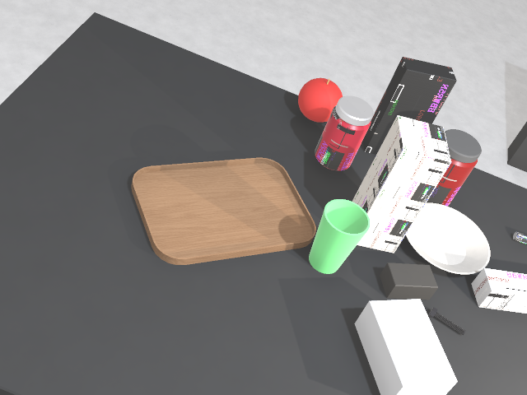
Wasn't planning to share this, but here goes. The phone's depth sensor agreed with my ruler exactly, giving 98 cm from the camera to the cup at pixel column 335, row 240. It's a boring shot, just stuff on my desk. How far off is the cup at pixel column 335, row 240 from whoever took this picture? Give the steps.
Distance ~ 98.0 cm (your figure)
So the depth is 98.0 cm.
